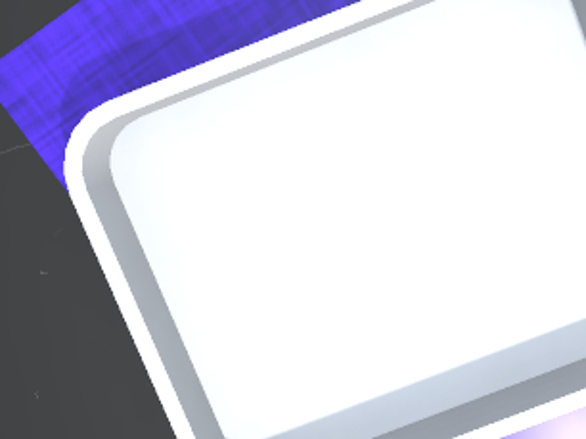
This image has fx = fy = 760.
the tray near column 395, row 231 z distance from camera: 14.4 inches
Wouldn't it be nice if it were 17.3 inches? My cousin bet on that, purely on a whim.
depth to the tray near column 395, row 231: 14.4 inches
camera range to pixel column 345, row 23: 12.7 inches
